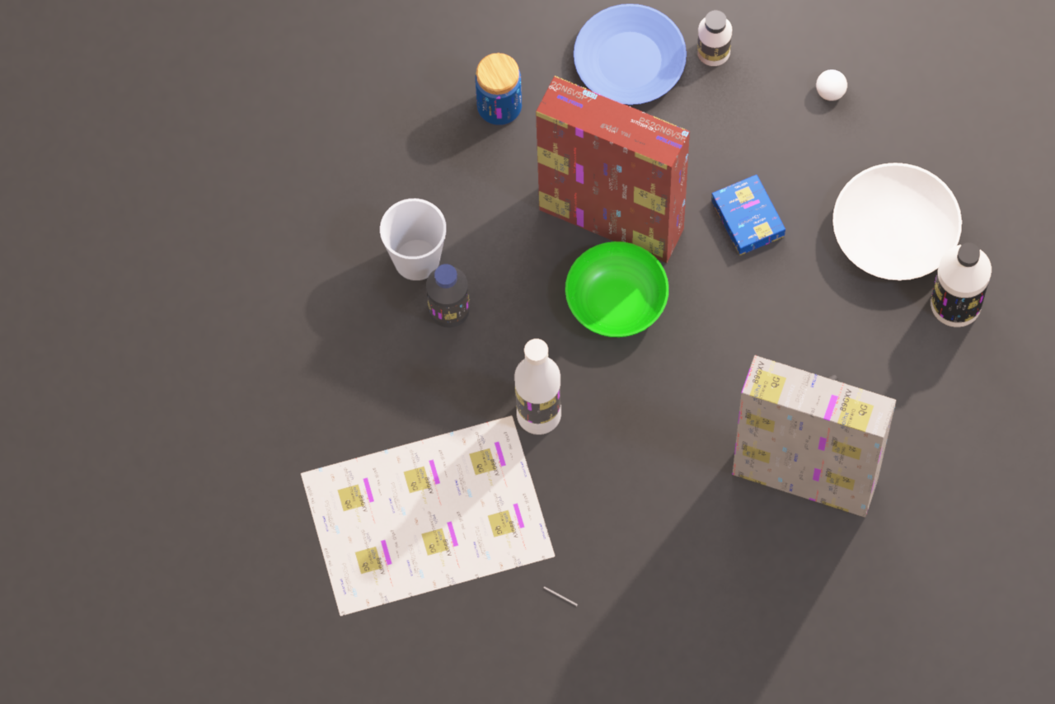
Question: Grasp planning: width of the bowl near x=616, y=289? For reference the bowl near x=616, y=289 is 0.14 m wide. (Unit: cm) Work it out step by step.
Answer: Real size: about 14.0 cm (from the question)
There's nothing to calculate: the width is 14.0 cm.
